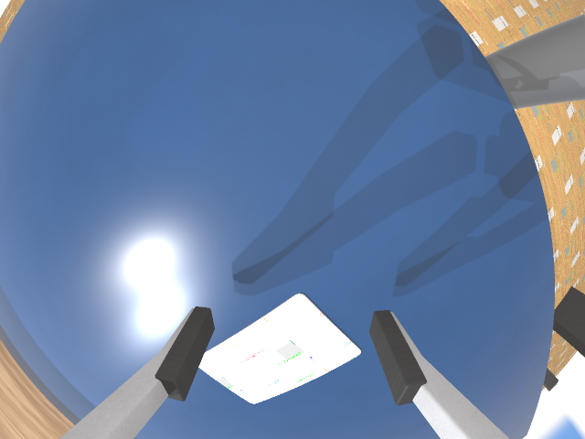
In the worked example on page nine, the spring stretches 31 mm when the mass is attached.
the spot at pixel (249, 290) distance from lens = 104 mm.
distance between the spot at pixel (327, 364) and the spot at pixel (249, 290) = 63 mm.
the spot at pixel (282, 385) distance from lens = 119 mm.
